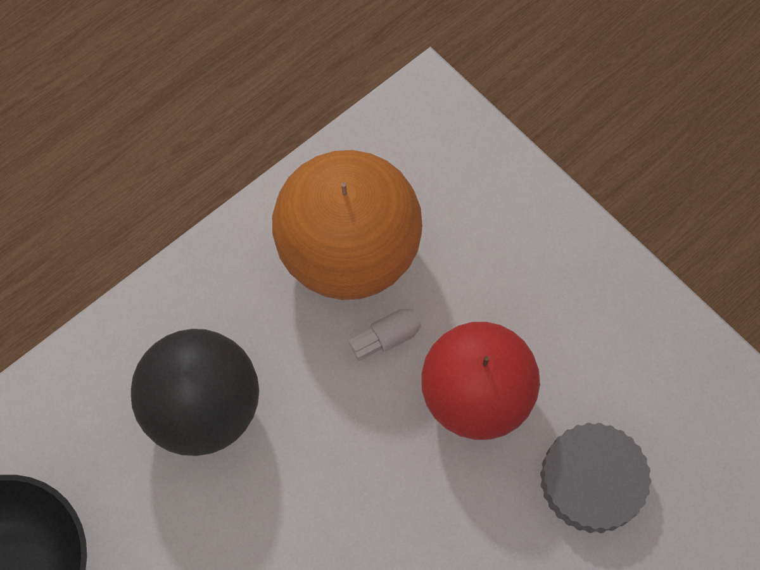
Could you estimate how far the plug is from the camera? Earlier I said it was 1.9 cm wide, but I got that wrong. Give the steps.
Physical size ≈ 1.7 cm
Edges: (377, 320), (392, 348)
Apparent size = √((392 - 377)² + (348 - 320)²) = 32 px
Focal length ≈ 1030 px
Depth = focal length · physical size / apparent size = 1030 · 1.7 / 32 = 54.7 cm
